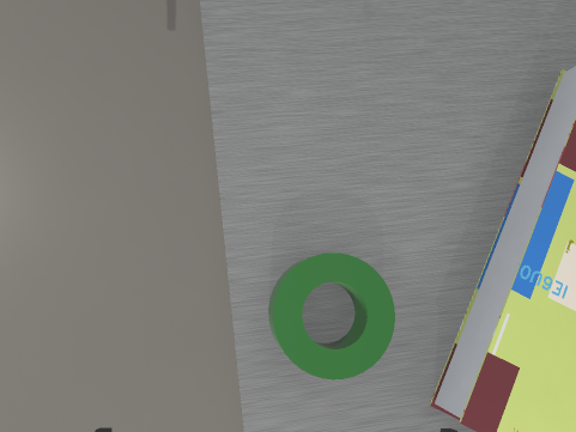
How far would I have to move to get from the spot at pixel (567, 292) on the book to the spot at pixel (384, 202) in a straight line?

9.6 cm.

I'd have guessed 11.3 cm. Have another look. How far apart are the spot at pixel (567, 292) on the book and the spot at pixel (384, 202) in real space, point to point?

9.6 cm.

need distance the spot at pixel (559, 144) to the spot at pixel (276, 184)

15.1 cm.

